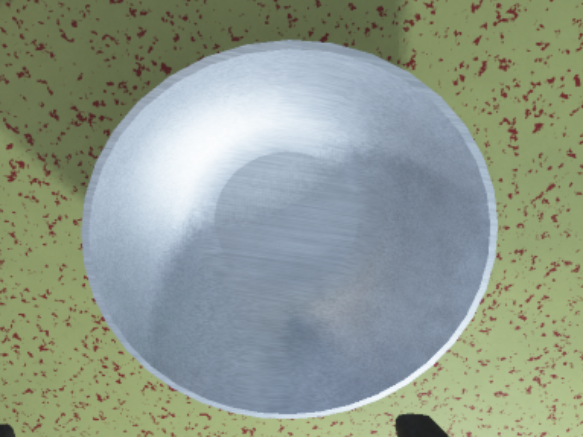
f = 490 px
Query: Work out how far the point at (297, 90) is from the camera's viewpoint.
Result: 0.206 metres
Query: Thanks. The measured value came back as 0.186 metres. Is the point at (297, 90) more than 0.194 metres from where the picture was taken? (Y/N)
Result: N
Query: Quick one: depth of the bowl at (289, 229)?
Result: 0.222 metres
